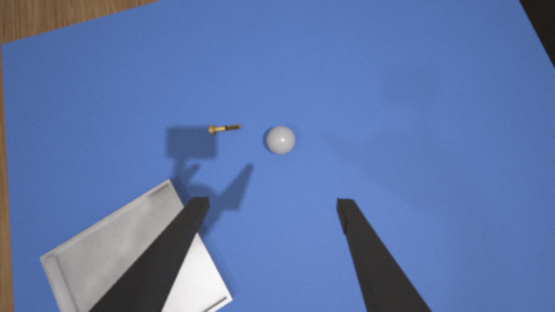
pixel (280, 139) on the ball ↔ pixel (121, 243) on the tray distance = 26.8 cm.
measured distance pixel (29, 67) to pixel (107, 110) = 16.6 cm.
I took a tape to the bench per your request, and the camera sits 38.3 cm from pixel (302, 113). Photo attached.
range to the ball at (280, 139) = 33.7 cm.
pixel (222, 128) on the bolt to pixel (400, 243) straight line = 29.3 cm.
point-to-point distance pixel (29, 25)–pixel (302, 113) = 162 cm.
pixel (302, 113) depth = 38.3 cm.
